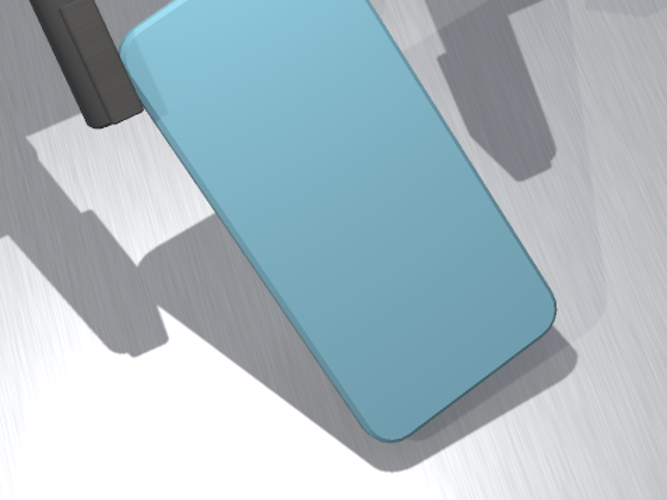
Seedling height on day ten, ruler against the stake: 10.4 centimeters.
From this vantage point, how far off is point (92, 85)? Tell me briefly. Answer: Looks like 50.9 centimeters.
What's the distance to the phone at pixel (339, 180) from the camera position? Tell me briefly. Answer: 53.9 centimeters, roughly.
